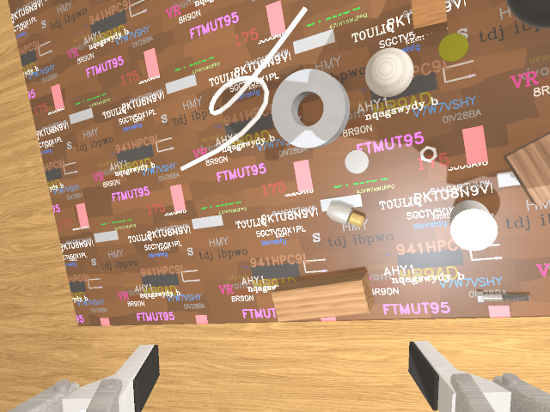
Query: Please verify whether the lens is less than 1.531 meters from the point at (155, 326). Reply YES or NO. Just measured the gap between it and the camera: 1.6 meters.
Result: NO
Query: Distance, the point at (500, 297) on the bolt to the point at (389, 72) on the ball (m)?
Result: 0.228 meters
